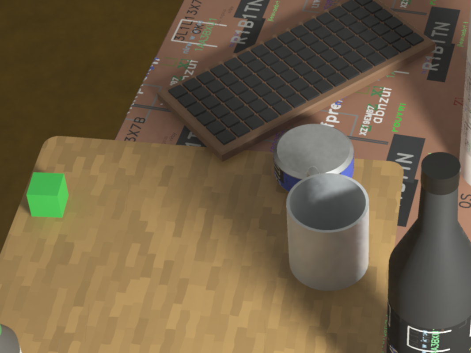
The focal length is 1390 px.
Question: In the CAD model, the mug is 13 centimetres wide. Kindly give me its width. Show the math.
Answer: Actual size: about 13.0 cm (your figure)
Answer: 13.0 cm
